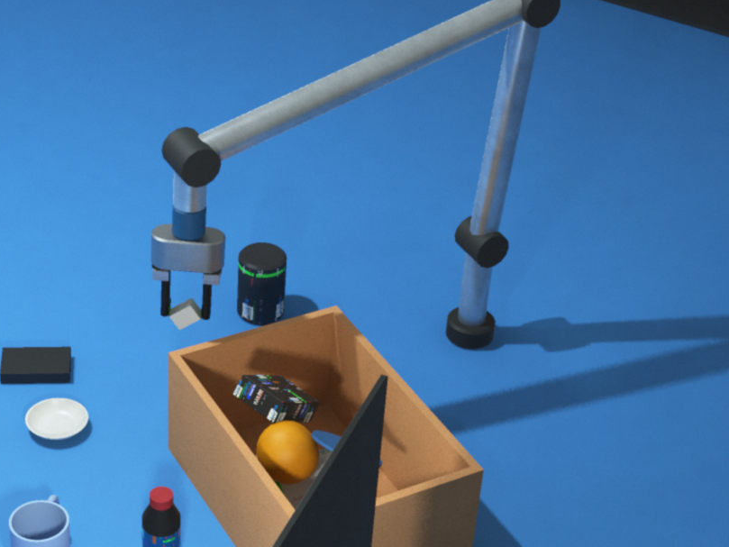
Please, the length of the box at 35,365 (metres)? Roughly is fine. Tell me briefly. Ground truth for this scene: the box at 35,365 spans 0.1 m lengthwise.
0.1 m.
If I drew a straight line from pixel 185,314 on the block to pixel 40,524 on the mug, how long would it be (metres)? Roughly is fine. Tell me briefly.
0.3 m
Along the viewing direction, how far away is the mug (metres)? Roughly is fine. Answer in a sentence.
The depth is 2.1 m.
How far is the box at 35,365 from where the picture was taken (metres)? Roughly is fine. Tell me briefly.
2.4 m from the camera.
